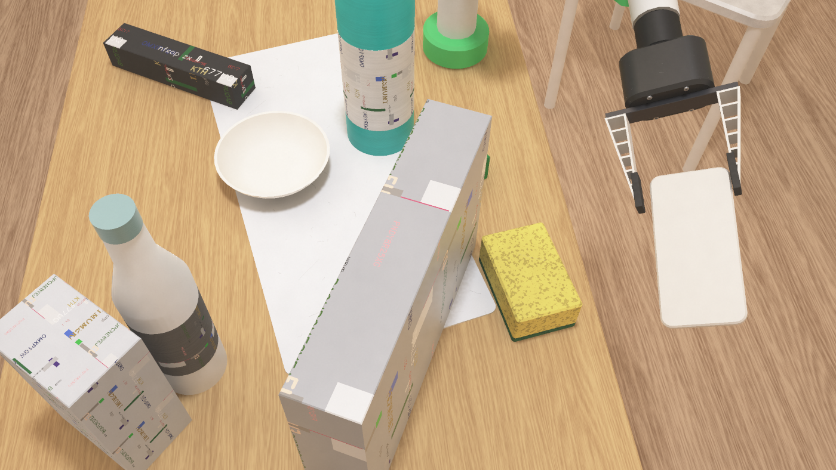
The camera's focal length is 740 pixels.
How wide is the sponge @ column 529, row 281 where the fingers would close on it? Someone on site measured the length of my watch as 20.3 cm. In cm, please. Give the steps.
Distance ≈ 70.0 cm
Opposite edges: (493, 295), (563, 266)
Span in pixels = √((563 − 493)² + (295 − 266)²) = 76 px
Real span = distance × span in pixels / focal length = 70.0 × 76 / 740 = 7.2 cm
